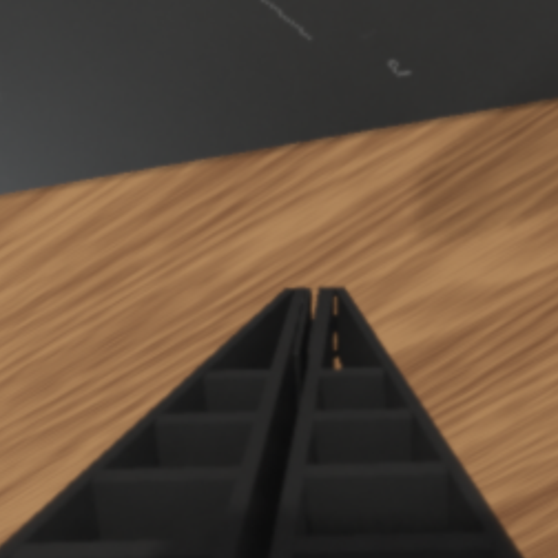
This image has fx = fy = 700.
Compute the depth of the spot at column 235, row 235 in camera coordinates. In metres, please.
0.135
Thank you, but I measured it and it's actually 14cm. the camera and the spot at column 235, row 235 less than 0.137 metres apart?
no
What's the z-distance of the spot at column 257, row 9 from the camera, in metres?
0.121
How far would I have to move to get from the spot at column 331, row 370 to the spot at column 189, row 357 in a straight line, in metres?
0.067
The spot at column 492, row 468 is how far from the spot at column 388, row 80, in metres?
0.086
